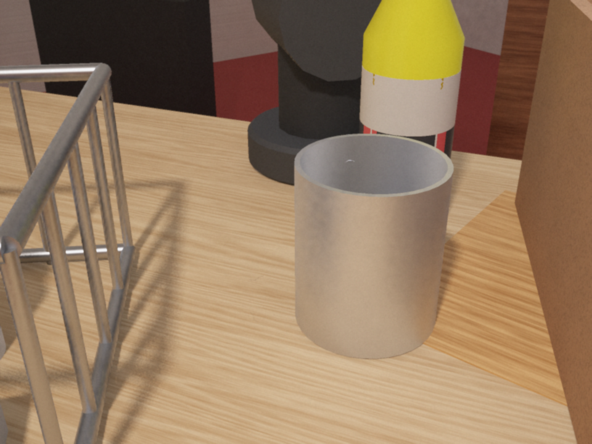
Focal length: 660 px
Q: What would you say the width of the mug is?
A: About 0.082 m
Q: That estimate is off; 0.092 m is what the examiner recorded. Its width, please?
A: 0.092 m
